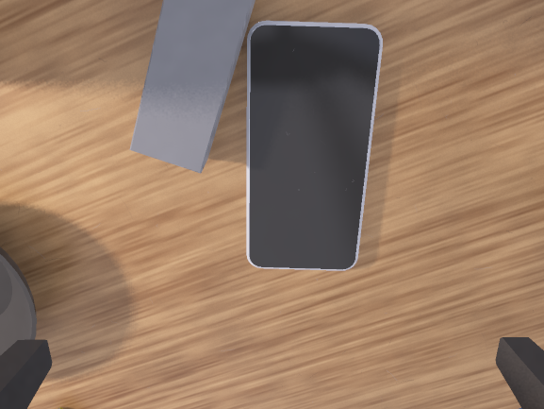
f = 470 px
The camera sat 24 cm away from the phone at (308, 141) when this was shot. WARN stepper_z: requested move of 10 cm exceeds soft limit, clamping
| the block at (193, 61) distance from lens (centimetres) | 21 |
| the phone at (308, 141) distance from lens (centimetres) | 24 |
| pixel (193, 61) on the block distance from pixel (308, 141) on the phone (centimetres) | 6.8 |
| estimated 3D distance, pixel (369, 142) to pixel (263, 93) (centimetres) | 5.8 |
